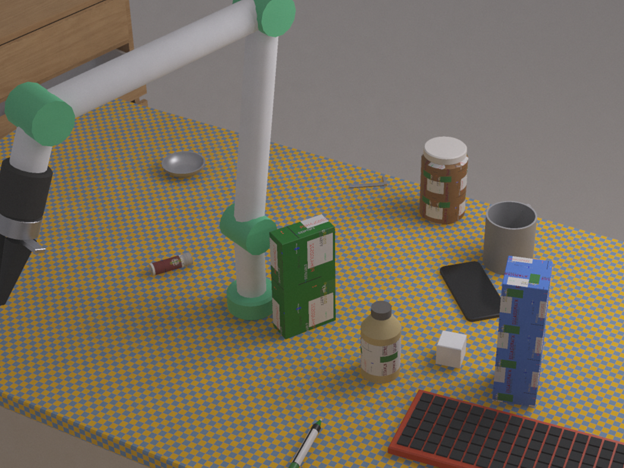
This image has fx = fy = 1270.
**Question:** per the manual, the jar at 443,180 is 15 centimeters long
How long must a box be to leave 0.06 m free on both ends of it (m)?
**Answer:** 0.27 m

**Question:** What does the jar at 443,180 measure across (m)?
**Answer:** approximately 0.08 m

